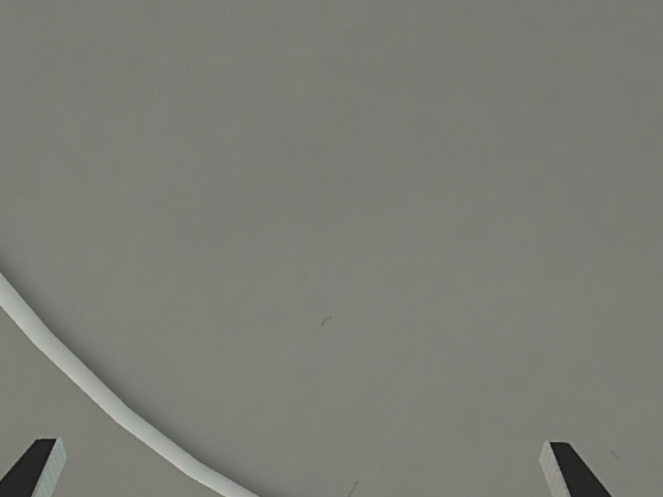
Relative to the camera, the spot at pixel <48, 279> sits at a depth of 16.4 cm.
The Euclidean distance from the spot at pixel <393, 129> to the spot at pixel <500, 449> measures 11.5 cm.
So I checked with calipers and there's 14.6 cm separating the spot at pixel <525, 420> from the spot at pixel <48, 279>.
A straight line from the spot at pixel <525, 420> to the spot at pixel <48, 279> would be 14.6 cm long.
